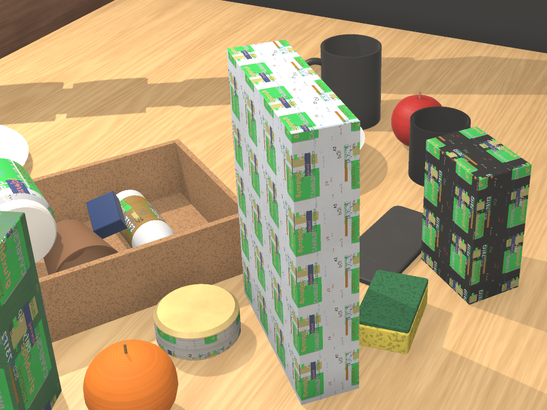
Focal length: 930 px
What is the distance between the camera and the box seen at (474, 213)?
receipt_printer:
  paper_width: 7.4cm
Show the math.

True size ≈ 18.6 cm
Edges: (472, 303), (479, 128)
Size in pixels = √((479 − 472)² + (303 − 128)²) = 175 px
Depth = focal length × true size ÷ size in pixels = 930 × 18.6 ÷ 175 = 98.8 cm
